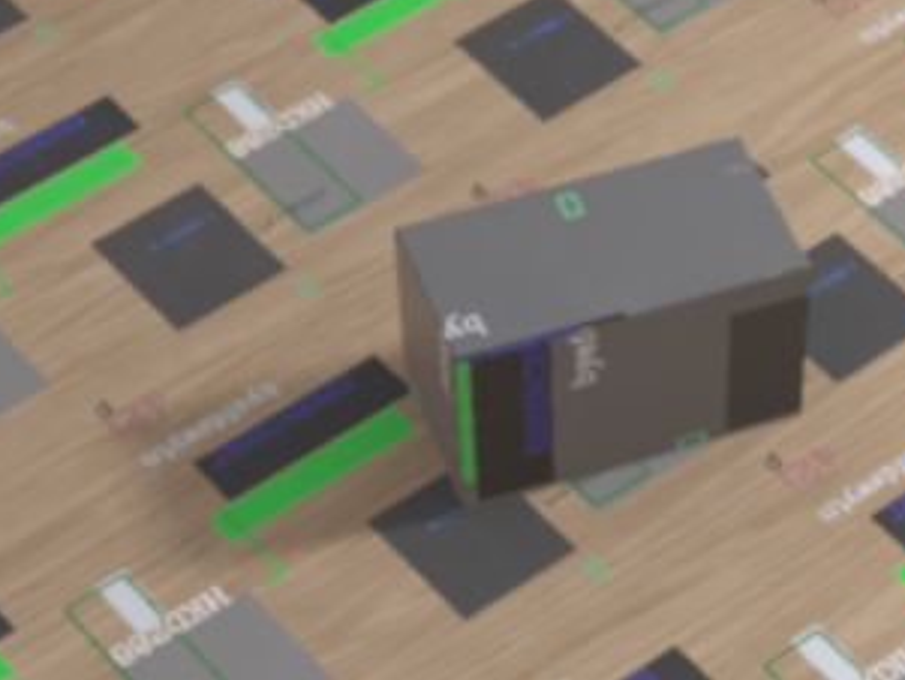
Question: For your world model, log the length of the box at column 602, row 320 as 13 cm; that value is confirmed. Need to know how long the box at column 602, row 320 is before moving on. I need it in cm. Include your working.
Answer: Real size = 13.0 cm (as stated)
There's nothing to calculate: the length is 13.0 cm.
